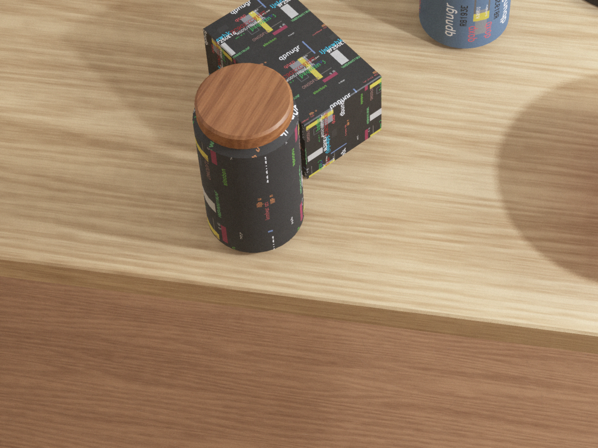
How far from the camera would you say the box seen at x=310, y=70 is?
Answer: About 1280 mm
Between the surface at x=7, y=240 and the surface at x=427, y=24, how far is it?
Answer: About 399 mm
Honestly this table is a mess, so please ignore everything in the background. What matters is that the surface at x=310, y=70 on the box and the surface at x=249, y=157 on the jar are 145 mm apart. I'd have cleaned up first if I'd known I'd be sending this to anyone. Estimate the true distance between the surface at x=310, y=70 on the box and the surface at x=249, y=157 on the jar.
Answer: 145 mm
